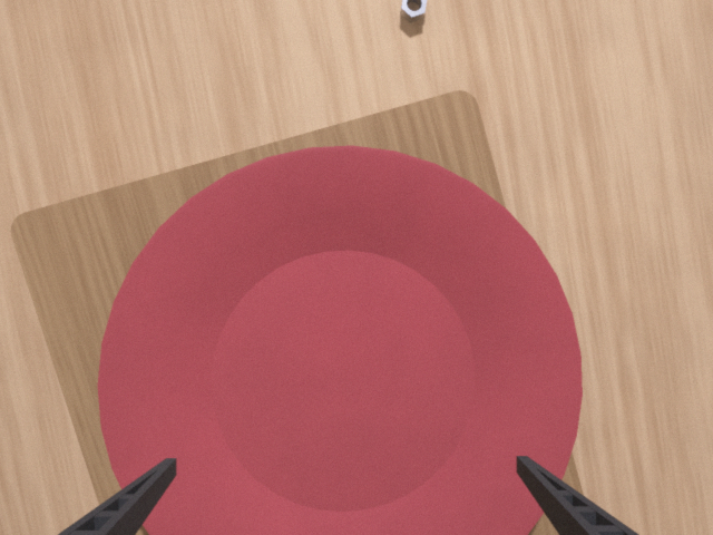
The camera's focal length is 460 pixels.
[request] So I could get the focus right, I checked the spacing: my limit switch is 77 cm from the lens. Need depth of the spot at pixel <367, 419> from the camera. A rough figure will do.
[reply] 26 cm.
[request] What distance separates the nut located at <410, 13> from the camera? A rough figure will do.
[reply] 25 cm.
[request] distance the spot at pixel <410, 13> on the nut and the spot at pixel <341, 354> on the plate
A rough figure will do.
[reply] 19 cm.
